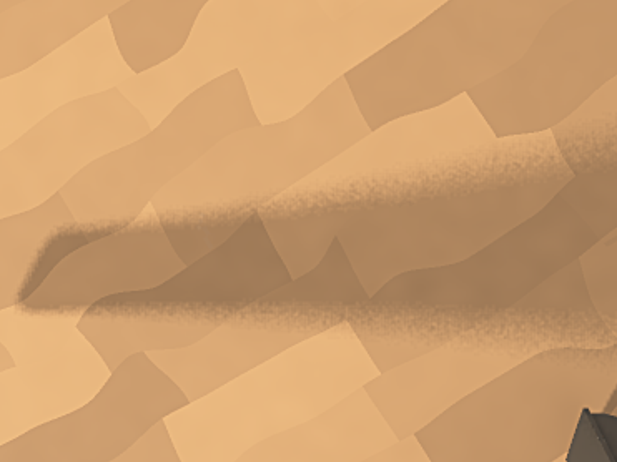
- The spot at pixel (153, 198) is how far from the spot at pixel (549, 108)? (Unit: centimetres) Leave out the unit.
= 5.8
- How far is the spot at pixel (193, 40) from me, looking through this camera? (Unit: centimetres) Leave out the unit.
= 14.2
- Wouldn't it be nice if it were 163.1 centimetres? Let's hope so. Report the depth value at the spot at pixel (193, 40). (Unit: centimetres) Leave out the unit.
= 14.2
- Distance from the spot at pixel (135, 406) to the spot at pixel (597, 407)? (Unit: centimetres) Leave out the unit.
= 6.5
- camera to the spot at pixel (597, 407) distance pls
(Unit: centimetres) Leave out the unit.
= 13.2
